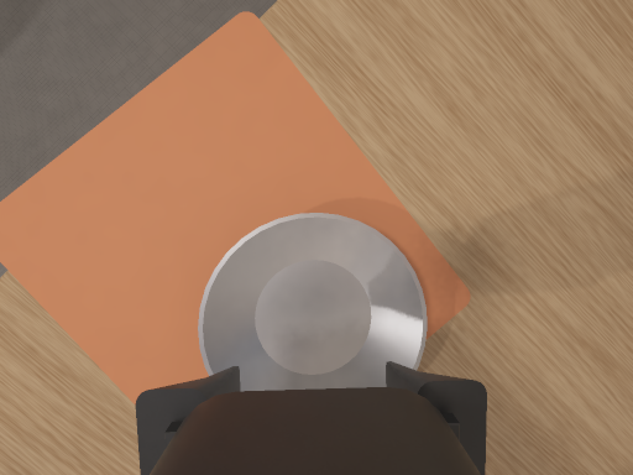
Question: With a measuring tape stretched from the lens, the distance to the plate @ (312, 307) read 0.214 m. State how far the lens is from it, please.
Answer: 0.214 m

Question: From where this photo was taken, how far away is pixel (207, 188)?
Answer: 0.208 m

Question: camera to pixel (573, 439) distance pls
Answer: 0.239 m

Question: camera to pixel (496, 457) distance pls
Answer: 0.235 m

